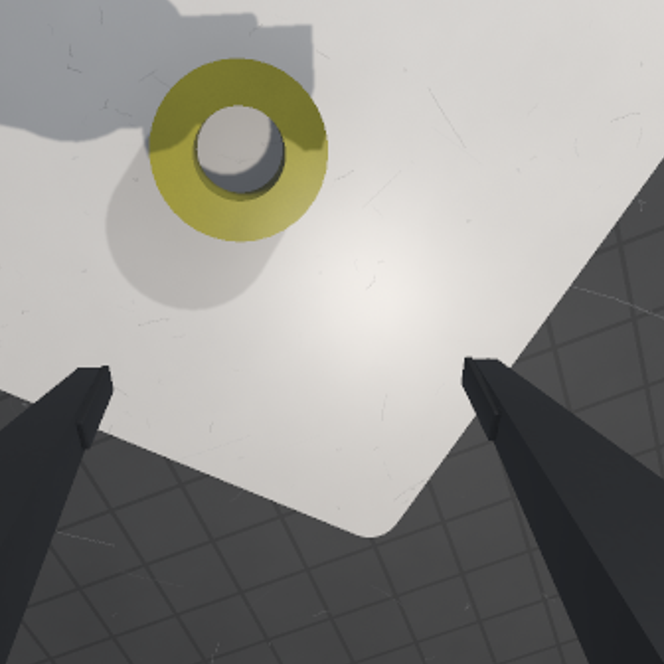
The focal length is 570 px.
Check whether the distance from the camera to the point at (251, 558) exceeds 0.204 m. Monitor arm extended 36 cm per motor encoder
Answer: yes
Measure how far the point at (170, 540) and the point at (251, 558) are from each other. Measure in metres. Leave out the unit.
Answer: 0.041
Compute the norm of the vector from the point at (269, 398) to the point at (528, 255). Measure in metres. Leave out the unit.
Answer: 0.124
